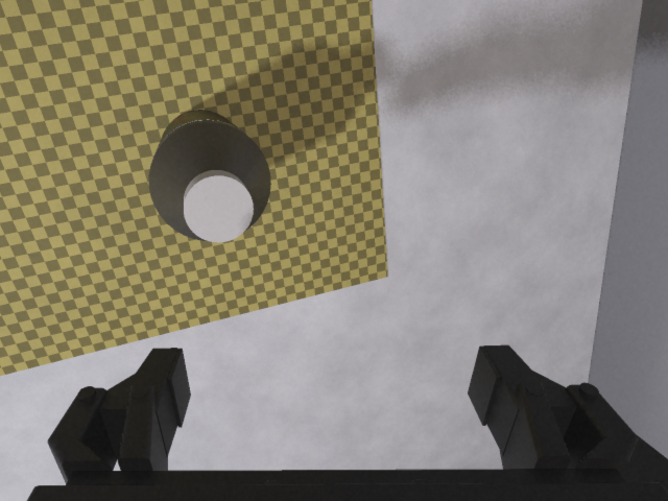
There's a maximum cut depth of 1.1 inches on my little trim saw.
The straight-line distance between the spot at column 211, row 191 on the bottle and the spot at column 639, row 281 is 25 inches.
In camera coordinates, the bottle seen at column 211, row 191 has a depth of 7 inches.
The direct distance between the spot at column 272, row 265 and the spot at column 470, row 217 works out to 8 inches.
